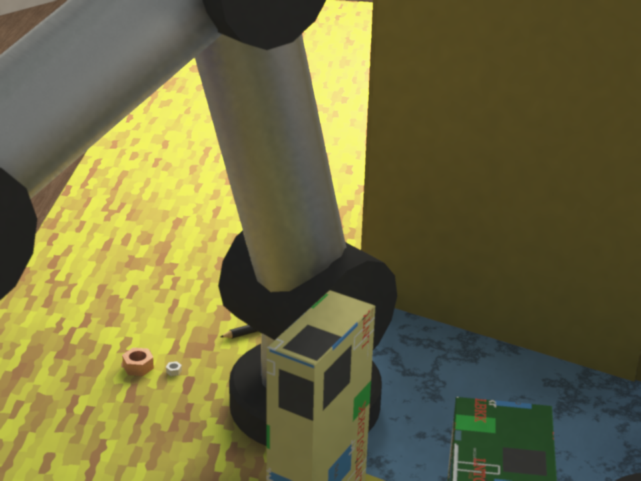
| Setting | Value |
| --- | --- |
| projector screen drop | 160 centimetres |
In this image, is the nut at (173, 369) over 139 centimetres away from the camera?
No
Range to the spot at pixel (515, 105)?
105.7 centimetres
